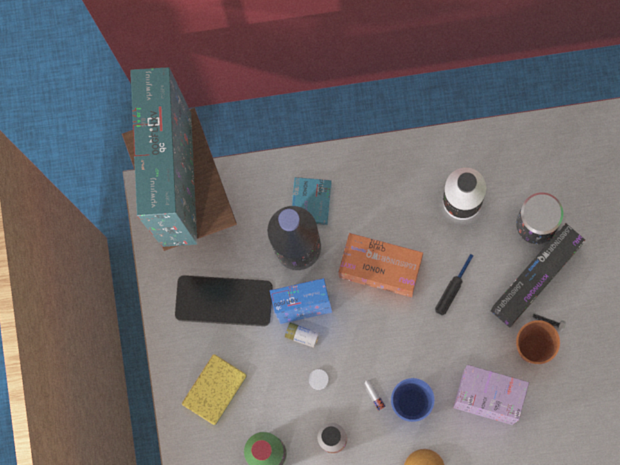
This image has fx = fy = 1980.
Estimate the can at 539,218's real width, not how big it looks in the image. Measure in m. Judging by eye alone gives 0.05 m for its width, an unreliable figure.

0.06 m

